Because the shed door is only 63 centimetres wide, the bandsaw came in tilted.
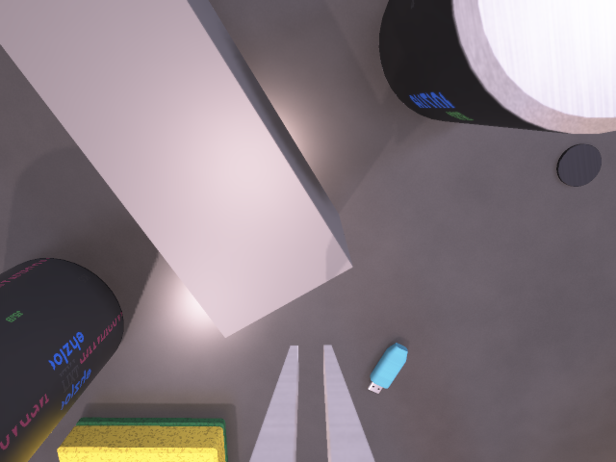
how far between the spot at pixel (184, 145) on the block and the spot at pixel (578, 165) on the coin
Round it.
about 19 centimetres
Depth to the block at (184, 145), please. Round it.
about 13 centimetres
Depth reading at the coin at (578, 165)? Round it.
about 21 centimetres
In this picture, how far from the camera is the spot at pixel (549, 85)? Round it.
about 9 centimetres
